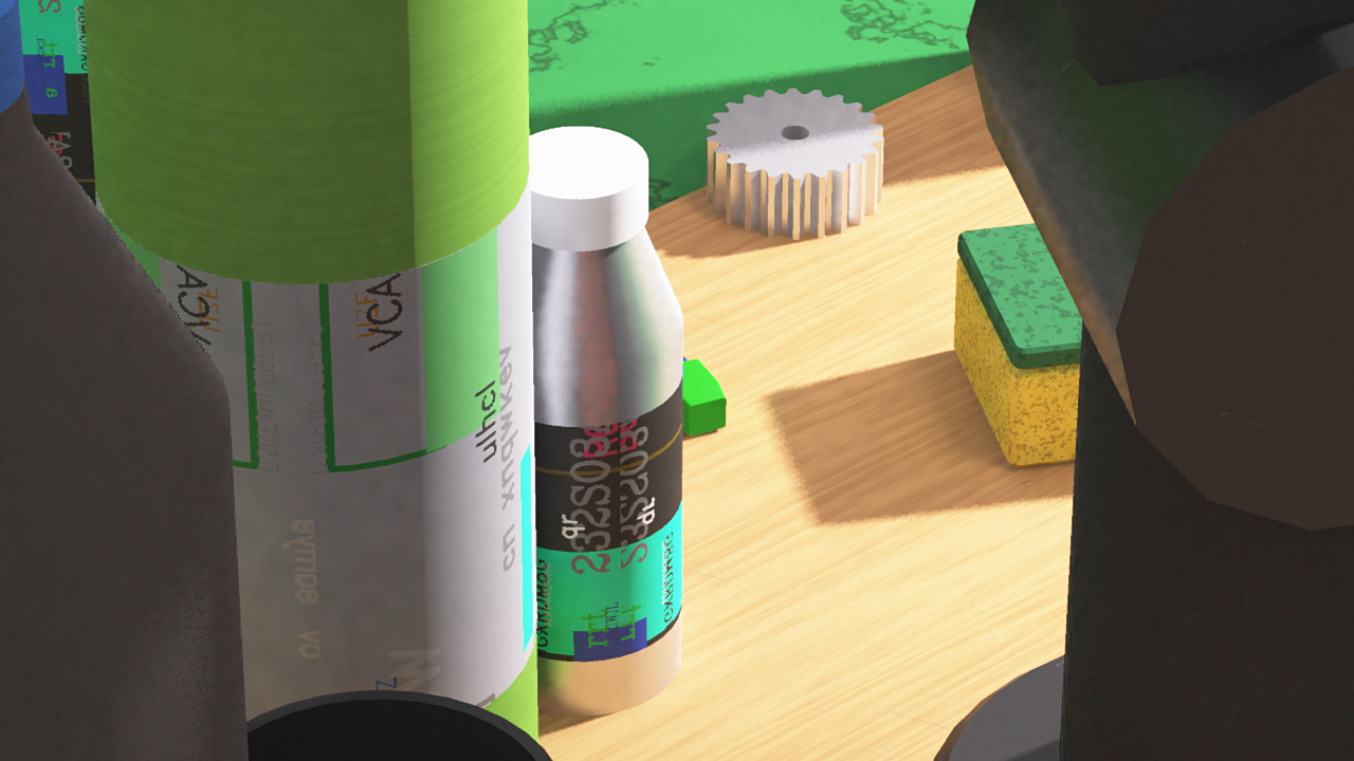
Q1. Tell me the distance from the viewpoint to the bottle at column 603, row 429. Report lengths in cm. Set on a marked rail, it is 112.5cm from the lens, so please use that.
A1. I'll go with the given 112.5cm.

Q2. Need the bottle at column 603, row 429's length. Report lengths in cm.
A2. It's 13.5cm long.

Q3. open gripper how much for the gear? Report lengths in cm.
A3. 4.5cm

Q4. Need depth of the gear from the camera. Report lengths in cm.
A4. Depth: 133.1cm.

